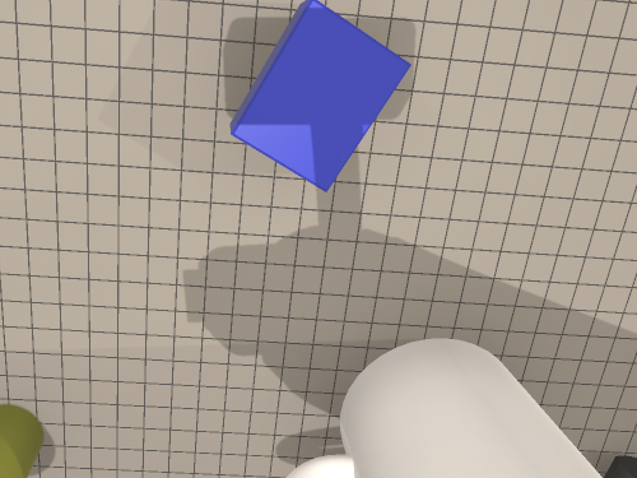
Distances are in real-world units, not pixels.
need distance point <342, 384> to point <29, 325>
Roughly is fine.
14 cm

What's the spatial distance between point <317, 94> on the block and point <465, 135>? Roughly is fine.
7 cm

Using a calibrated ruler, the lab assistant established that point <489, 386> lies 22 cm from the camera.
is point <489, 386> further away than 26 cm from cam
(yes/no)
no

